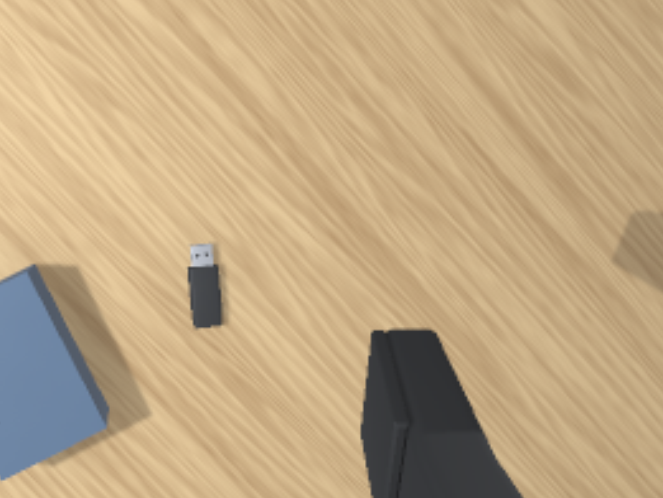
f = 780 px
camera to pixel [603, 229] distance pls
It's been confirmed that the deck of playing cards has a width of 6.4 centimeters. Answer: 49 centimeters
